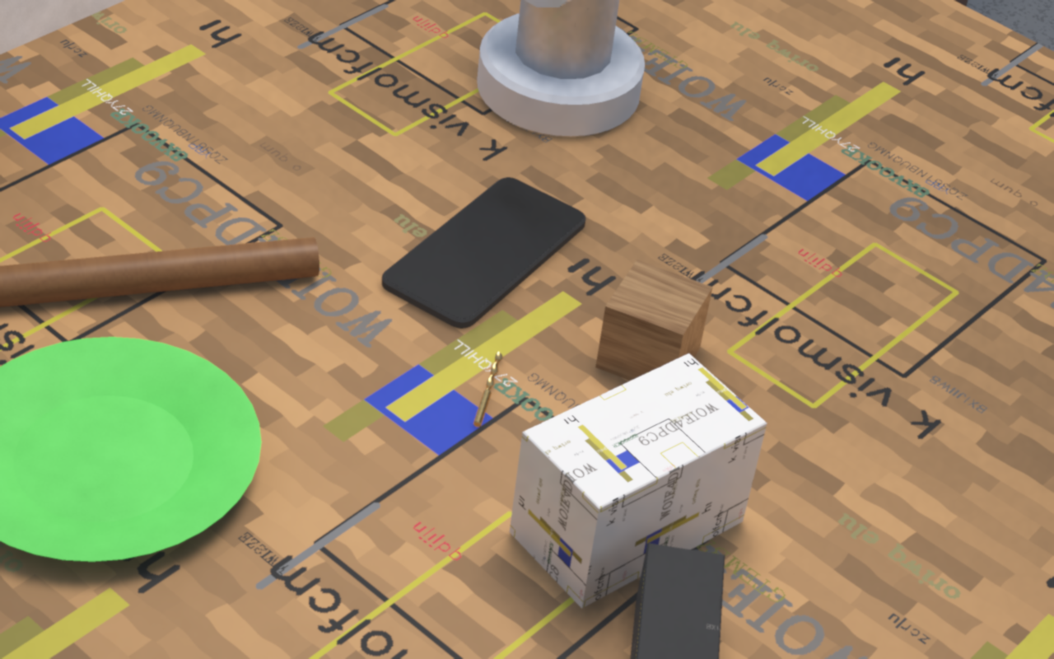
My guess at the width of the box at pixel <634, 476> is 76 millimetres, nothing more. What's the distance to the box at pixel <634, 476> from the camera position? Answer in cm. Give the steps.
Real size ~ 9.5 cm
Edge pixels: (595, 397), (675, 546)
Apparent size = sqrt((675 - 595)**2 + (546 - 397)**2) = 169 px
Focal length ~ 1950 px
Distance from the camera = focal length * real size / apparent size = 1950 * 9.5 / 169 = 109.6 cm
